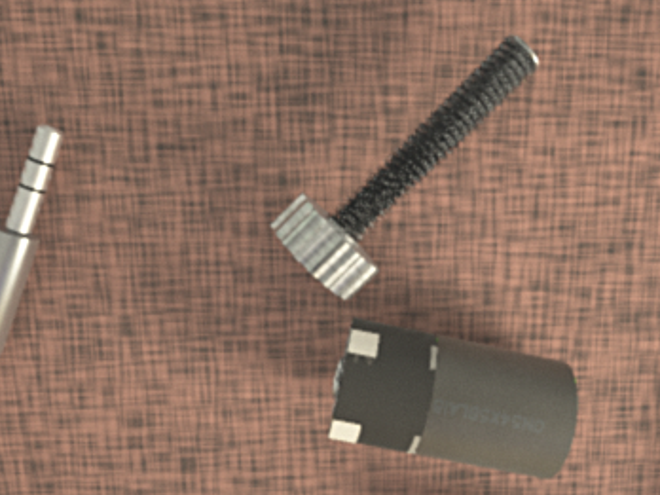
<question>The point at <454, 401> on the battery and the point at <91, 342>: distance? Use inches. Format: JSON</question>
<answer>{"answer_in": 4.2}</answer>
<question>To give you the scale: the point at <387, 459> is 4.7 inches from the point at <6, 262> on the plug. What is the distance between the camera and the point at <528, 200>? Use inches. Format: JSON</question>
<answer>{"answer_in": 6.6}</answer>
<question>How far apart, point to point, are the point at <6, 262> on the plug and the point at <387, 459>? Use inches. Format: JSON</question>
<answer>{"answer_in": 4.7}</answer>
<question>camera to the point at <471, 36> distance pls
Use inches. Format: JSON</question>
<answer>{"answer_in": 6.5}</answer>
